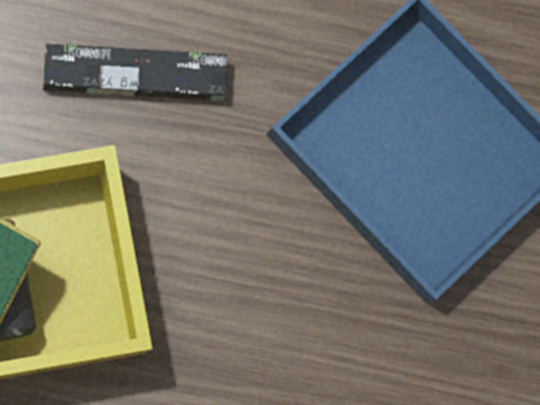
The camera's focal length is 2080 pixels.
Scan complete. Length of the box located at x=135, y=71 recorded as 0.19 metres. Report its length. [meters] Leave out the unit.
0.19
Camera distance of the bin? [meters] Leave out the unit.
2.19
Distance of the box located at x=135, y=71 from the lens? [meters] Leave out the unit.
2.17
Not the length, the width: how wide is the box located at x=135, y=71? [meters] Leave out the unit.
0.05
